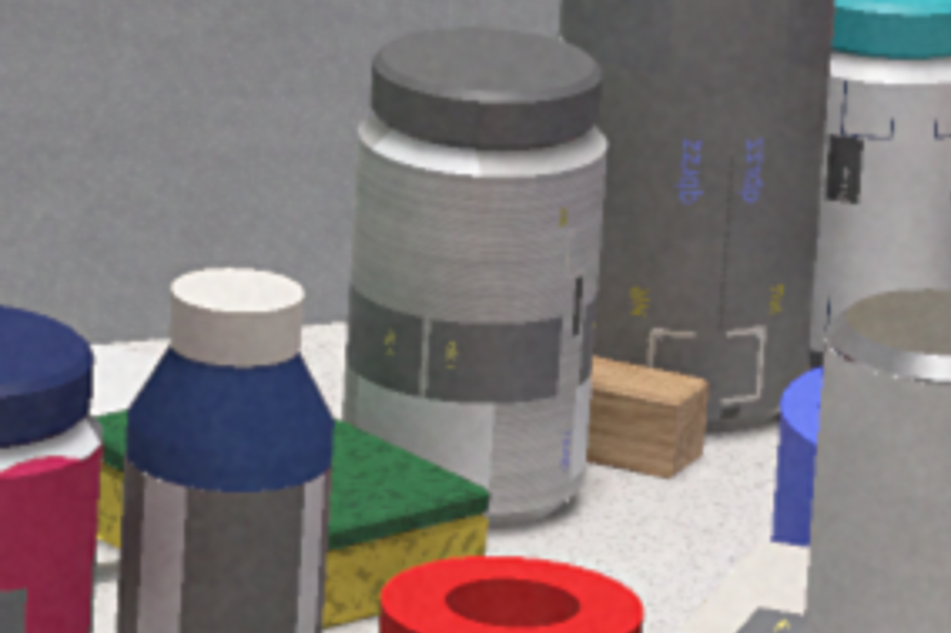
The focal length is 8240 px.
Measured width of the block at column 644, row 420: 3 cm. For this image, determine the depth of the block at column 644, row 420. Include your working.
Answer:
Physical span = 3.0 cm (your figure)
Edges: (591, 410), (706, 433)
Span in the image = sqrt((706 - 591)**2 + (433 - 410)**2) = 117 px
Depth = focal length * physical span / span in the image = 8240 * 3.0 / 117 = 211.3 cm
